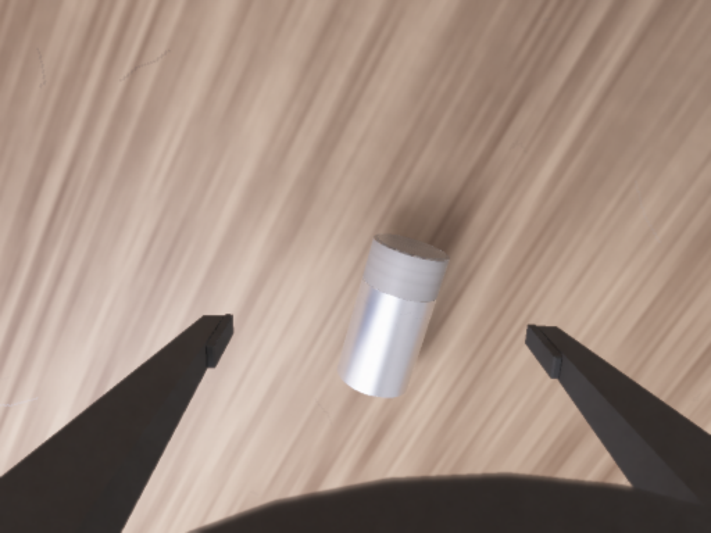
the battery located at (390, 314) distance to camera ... 6.7 inches.
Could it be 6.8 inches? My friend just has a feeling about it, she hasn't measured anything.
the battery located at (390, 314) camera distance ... 6.7 inches.
